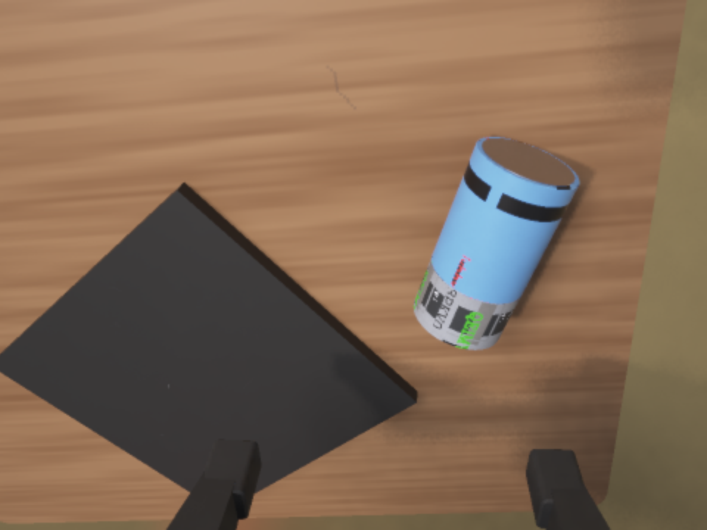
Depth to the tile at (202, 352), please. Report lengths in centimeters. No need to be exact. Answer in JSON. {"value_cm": 19}
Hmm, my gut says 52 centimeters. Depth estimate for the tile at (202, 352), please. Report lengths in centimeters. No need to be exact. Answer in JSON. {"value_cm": 19}
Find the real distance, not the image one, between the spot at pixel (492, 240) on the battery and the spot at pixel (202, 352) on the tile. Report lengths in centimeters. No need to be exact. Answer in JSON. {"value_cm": 10}
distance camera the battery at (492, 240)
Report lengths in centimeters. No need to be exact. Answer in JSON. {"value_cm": 13}
